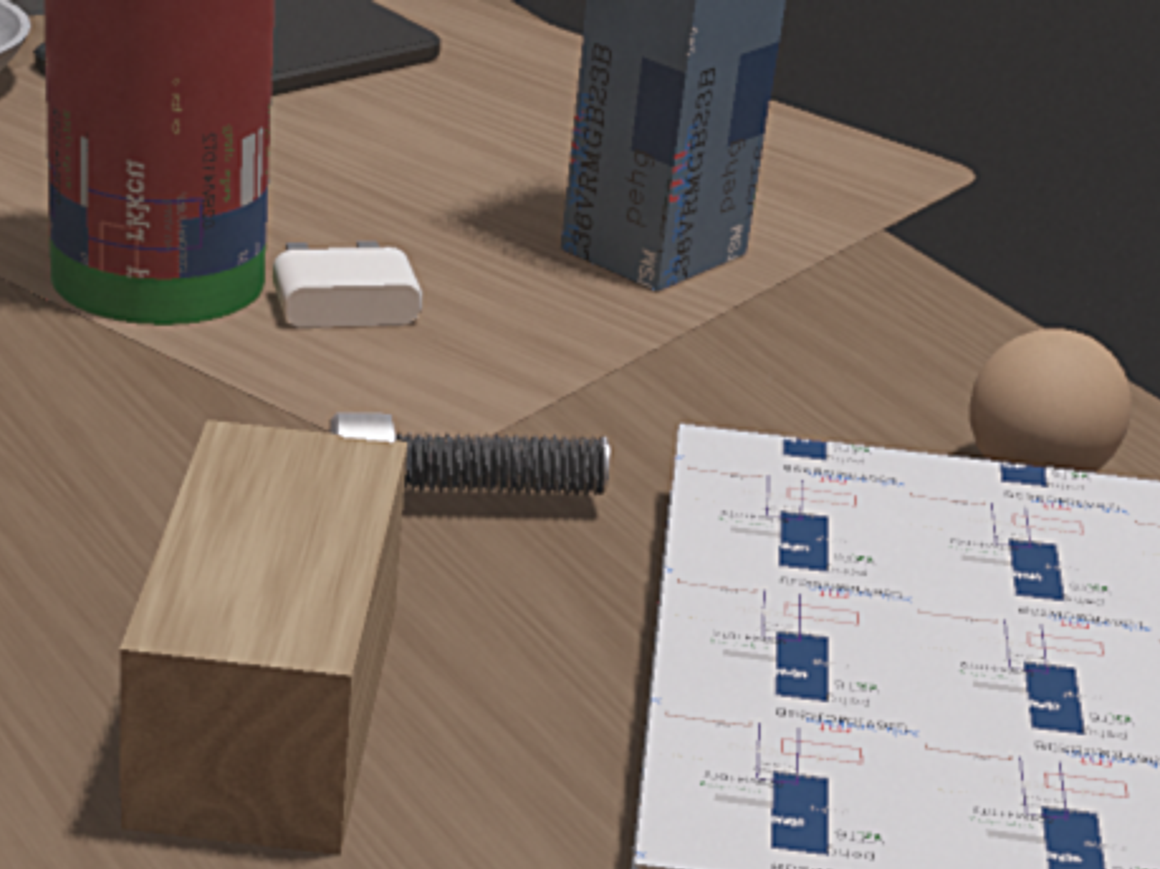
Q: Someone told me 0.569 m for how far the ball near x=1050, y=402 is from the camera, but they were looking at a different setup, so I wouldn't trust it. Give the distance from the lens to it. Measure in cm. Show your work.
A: Physical size ≈ 4.1 cm
Endpoints: (973, 389), (1129, 408)
Apparent size = sqrt((1129 - 973)^2 + (408 - 389)^2) = 157 px
Focal length ≈ 2490 px
Depth = focal length * physical size / apparent size = 2490 * 4.1 / 157 = 65.0 cm
